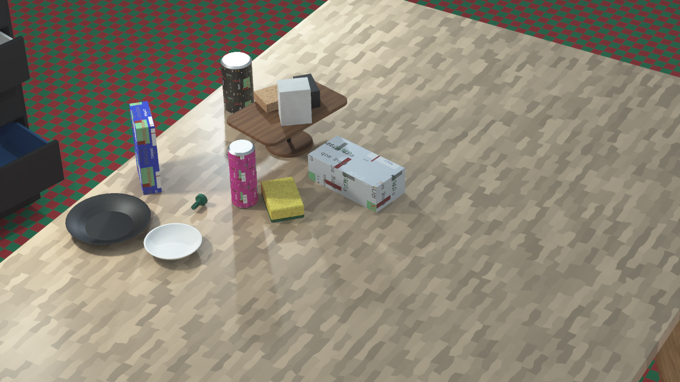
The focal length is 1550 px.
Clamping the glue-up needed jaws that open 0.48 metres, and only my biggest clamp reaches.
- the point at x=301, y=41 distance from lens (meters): 3.57
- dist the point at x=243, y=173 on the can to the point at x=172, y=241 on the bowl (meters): 0.19
